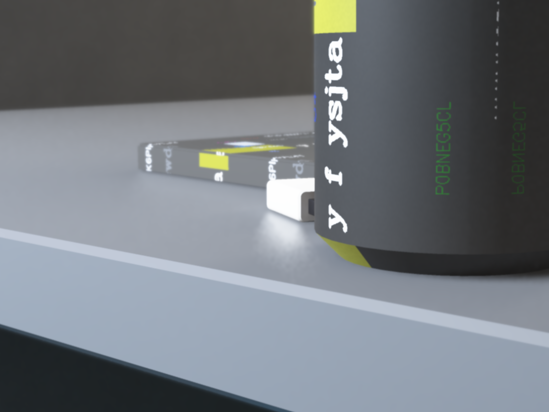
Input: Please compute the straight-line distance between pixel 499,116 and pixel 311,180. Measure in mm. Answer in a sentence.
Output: The segment joining pixel 499,116 and pixel 311,180 has a length of 115 millimetres.
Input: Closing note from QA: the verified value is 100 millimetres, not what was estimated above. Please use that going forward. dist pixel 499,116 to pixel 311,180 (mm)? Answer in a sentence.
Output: A straight line from pixel 499,116 to pixel 311,180 would be 100 millimetres long.
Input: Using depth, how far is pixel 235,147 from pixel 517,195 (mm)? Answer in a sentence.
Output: From pixel 235,147 to pixel 517,195 it is 188 millimetres.
